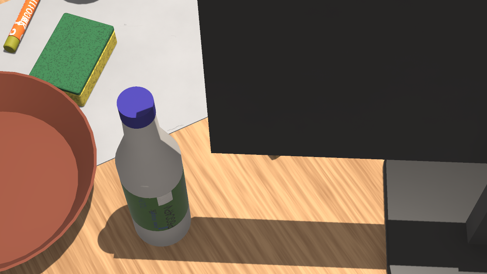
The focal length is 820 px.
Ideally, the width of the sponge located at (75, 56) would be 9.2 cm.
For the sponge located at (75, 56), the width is 6.9 cm.
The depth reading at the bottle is 72.2 cm.
